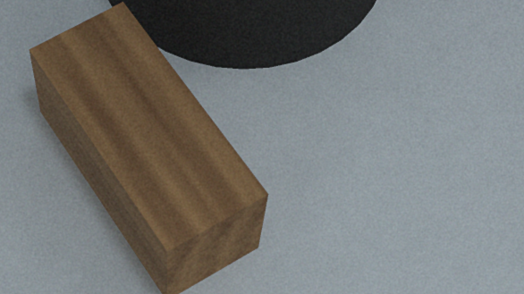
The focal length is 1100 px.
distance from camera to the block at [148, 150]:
266 mm
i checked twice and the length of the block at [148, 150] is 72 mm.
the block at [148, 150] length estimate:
72 mm
